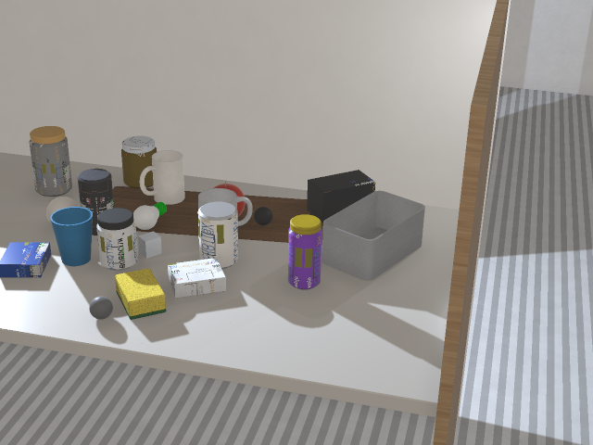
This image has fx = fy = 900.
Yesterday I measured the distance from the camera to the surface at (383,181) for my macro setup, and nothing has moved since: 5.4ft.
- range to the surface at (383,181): 5.4ft
